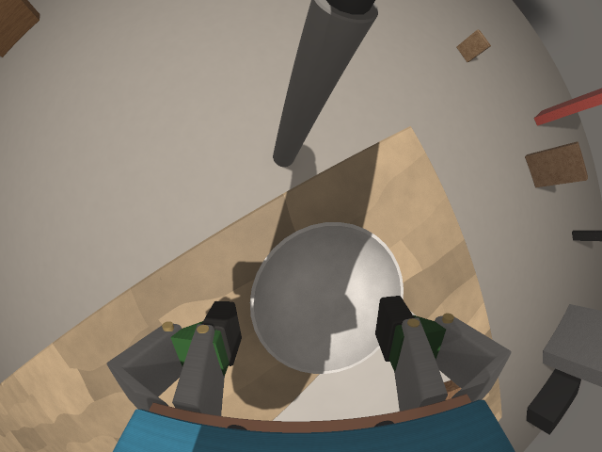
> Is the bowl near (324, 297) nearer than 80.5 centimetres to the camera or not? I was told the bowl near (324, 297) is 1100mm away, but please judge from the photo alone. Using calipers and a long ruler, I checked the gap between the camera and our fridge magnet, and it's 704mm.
yes
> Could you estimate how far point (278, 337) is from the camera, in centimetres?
21.2 centimetres
